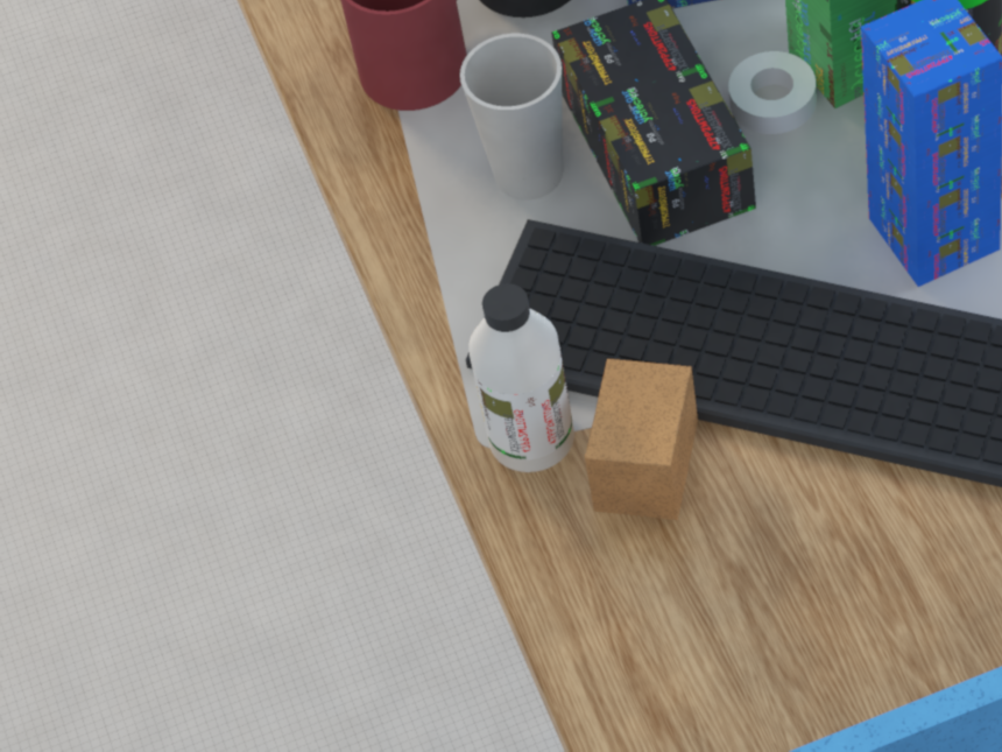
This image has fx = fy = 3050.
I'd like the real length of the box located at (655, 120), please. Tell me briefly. Somewhere around 0.18 meters.
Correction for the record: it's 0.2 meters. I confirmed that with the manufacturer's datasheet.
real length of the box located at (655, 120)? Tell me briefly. It's 0.2 meters long.
